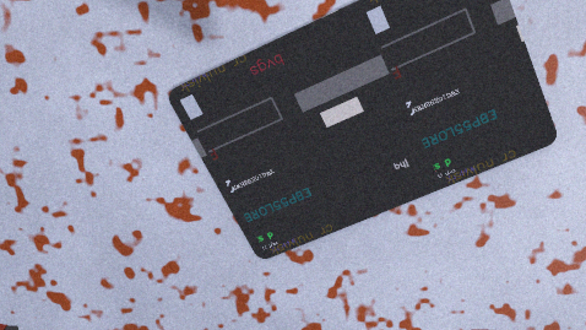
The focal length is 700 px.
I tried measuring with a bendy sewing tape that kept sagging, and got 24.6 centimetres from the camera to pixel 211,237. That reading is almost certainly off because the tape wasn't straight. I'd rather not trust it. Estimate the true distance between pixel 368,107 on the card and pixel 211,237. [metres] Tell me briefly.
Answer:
Just about 0.057 m.
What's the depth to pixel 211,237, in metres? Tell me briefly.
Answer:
About 0.196 m from the camera.
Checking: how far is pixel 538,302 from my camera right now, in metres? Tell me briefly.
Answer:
Approximately 0.198 m.
